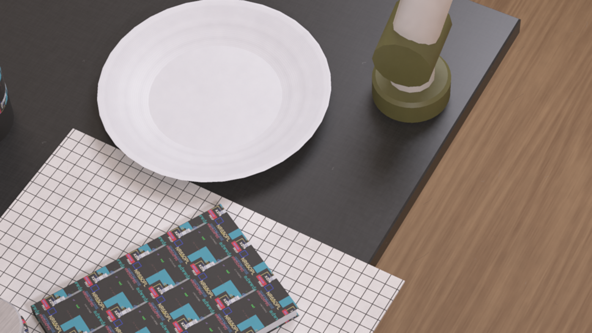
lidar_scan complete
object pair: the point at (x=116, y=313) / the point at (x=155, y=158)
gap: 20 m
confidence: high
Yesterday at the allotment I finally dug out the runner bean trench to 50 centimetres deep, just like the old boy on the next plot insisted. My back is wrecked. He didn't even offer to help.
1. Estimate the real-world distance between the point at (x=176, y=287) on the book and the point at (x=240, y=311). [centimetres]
8 centimetres.
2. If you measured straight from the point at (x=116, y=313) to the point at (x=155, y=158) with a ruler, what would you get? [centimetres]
Roughly 20 centimetres. The 20 m figure must have the wrong number or unit.
